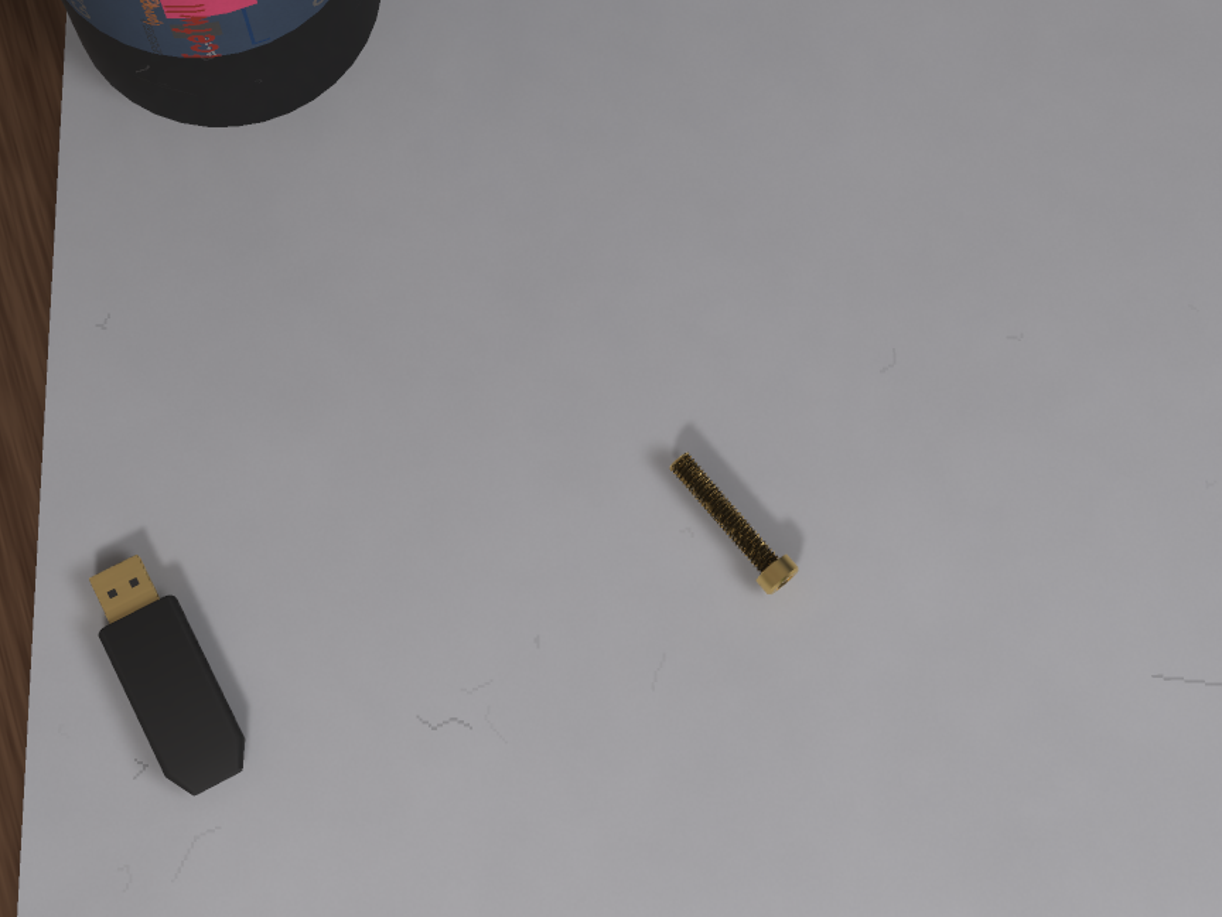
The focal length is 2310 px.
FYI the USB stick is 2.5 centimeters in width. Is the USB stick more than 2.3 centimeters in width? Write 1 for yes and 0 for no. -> 1
